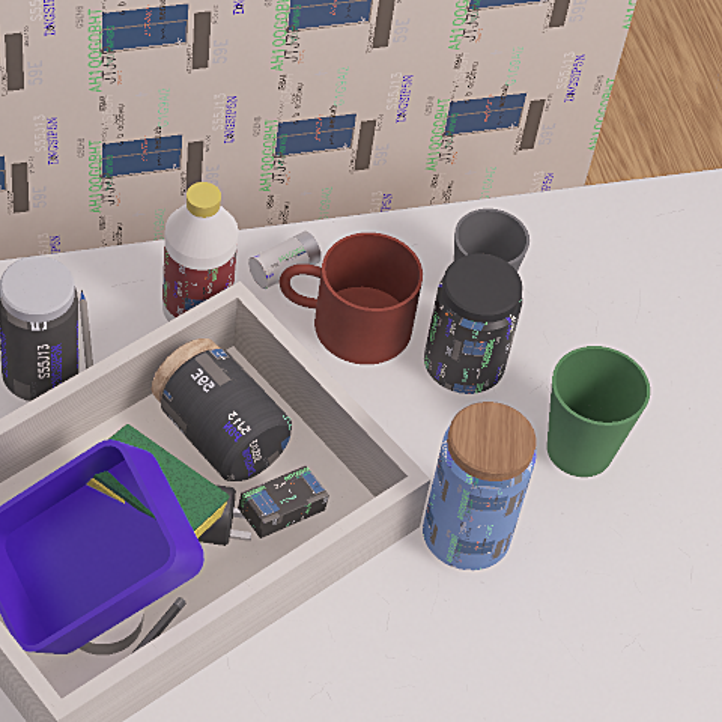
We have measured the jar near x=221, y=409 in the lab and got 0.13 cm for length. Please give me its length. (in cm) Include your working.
0.13 cm can't be right, so I'll go by the picture.
Depth ≈ 181.3 cm
Edge pixels: (170, 356), (271, 464)
Size in pixels = √((271 − 170)² + (464 − 356)²) = 148 px
Focal length ≈ 2090 px
True size = depth × size in pixels / focal length = 181.3 × 148 / 2090 = 12.8 cm
